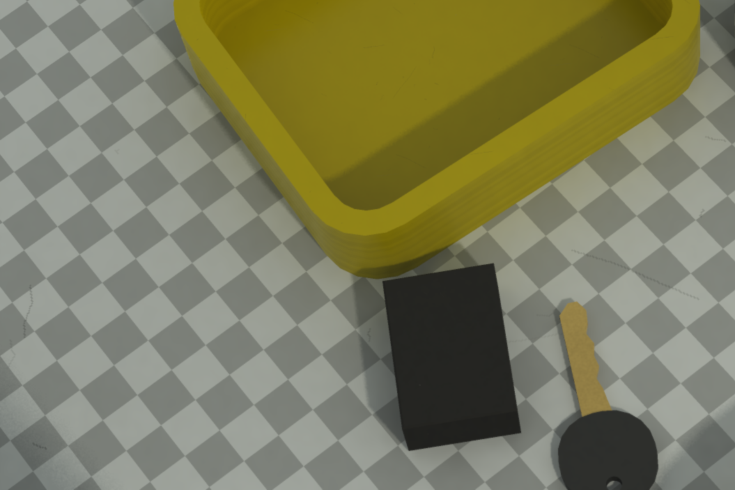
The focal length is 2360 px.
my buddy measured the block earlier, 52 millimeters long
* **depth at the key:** 706 millimeters
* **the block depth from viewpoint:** 705 millimeters
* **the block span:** 52 millimeters
